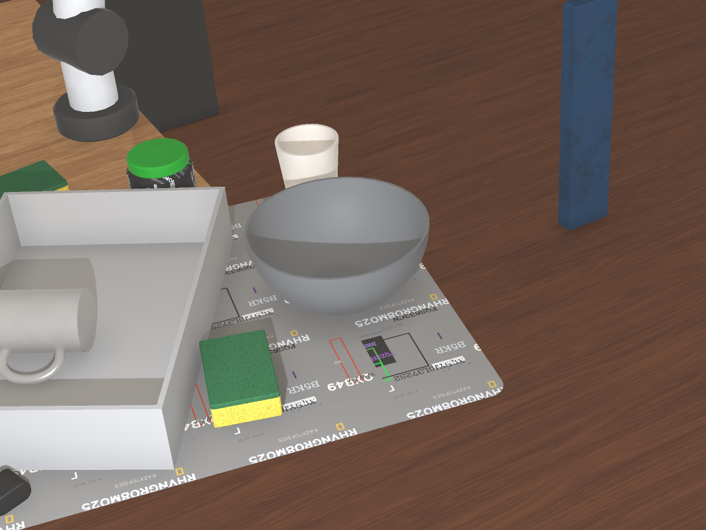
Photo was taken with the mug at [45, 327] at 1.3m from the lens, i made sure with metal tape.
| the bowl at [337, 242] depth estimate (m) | 1.45 |
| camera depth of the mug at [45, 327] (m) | 1.3 |
